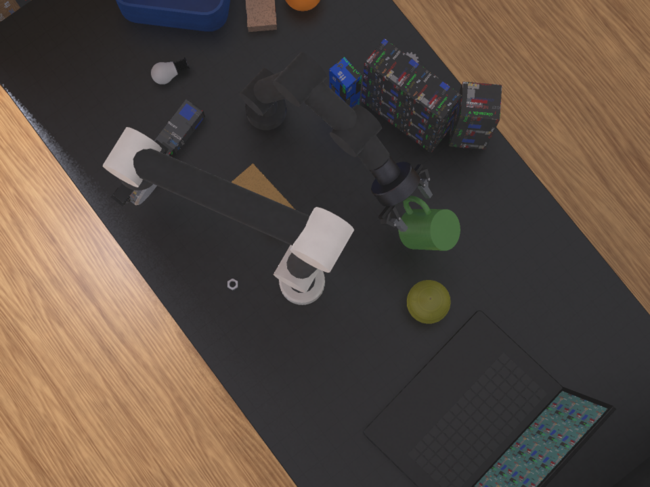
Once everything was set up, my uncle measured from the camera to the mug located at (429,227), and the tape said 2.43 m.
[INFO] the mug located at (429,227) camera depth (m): 2.43
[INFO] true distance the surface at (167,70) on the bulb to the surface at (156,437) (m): 1.46
